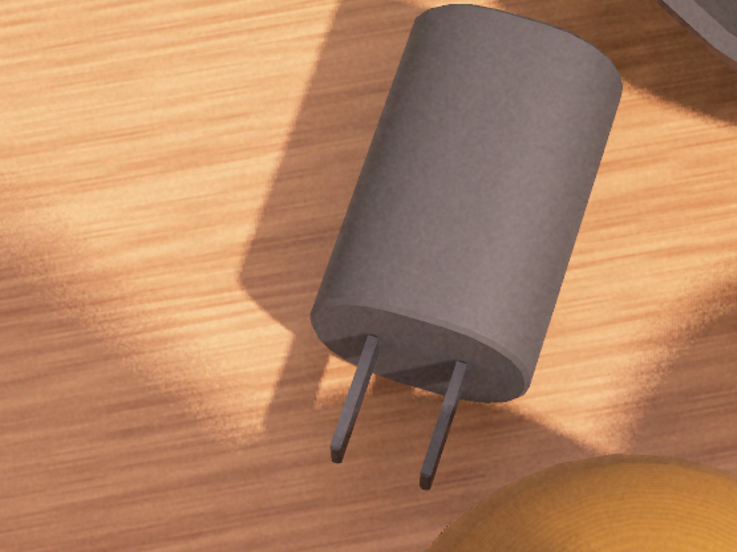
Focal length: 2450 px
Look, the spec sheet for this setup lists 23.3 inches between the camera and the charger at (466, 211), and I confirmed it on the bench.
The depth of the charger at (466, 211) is 23.3 inches.
